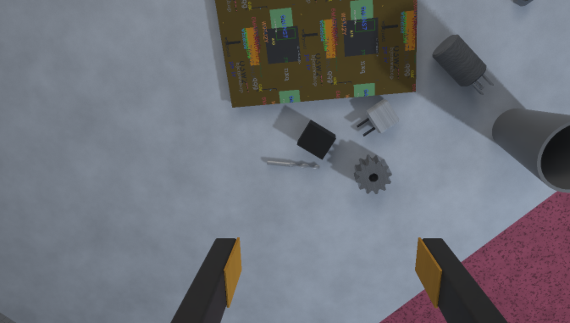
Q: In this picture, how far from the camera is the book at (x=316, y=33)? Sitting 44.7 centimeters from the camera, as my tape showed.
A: 44.7 centimeters
